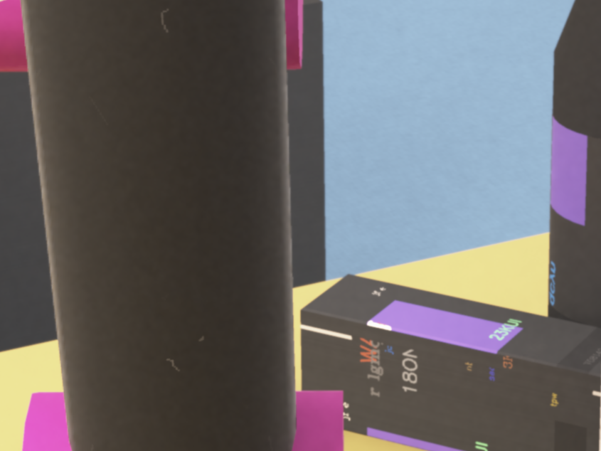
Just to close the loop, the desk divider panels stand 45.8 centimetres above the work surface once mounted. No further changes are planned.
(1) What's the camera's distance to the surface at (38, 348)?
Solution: Approximately 108 centimetres
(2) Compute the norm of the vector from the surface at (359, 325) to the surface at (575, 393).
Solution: Approximately 8.8 centimetres
